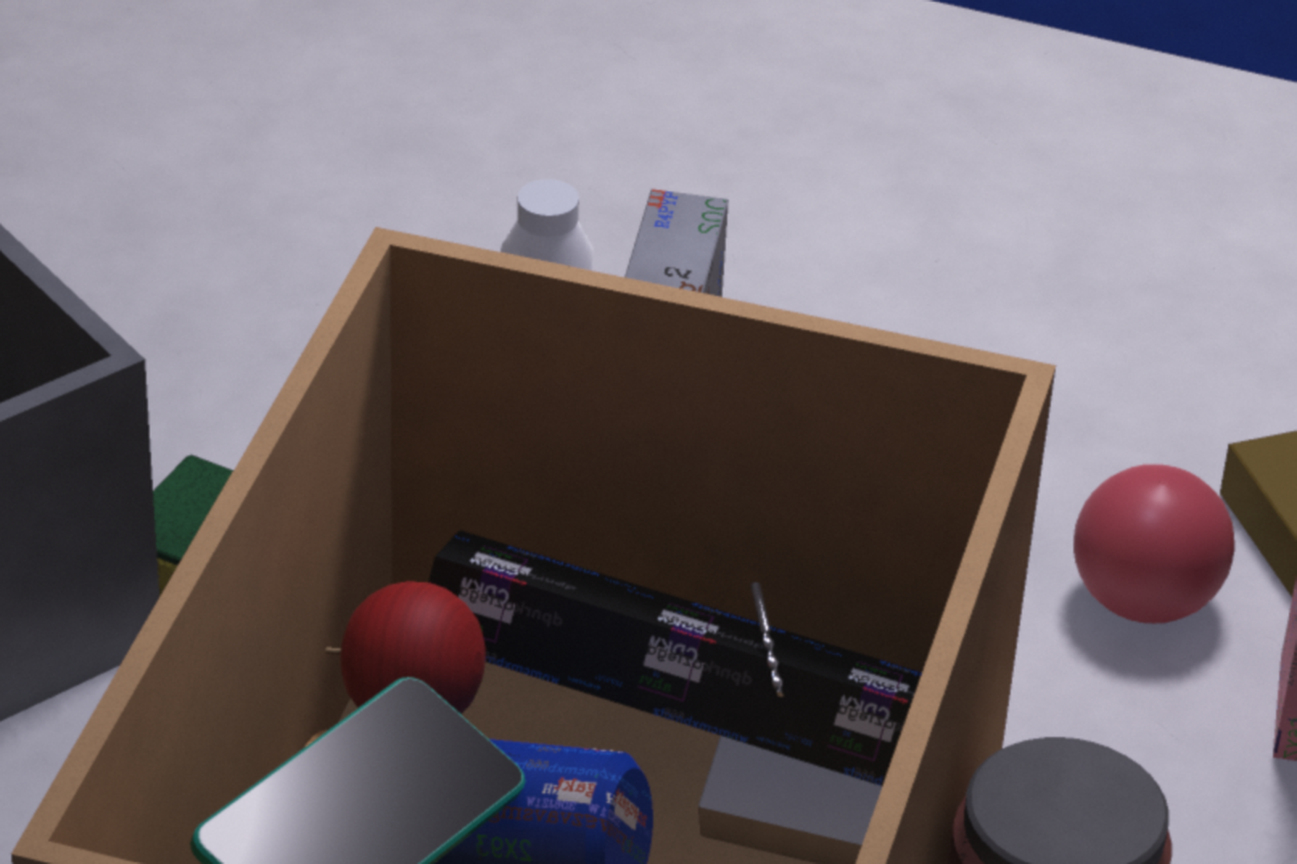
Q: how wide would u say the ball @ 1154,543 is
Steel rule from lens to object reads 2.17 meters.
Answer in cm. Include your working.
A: Depth = 217.0 cm (from the question)
Opposite edges: (1097, 600), (1208, 488)
Size in the image = sqrt((1208 - 1097)^2 + (600 - 488)^2) = 158 px
Focal length ≈ 3860 px
True size = depth * size in the image / focal length = 217.0 * 158 / 3860 = 8.9 cm
